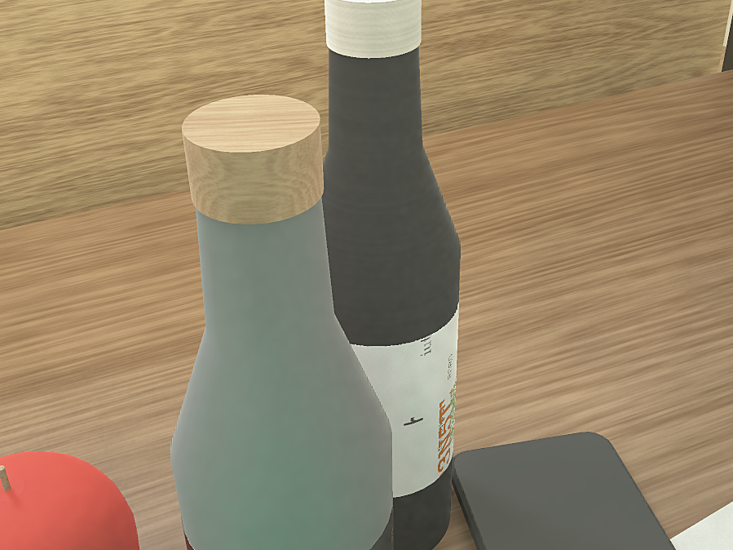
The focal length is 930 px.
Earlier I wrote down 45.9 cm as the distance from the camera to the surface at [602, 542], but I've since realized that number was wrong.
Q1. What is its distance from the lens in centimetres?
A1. Around 38.5 cm.

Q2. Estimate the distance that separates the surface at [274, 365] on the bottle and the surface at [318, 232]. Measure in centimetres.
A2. The distance is about 3.3 cm.

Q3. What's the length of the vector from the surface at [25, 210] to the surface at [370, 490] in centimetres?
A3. I'd say 50 cm.

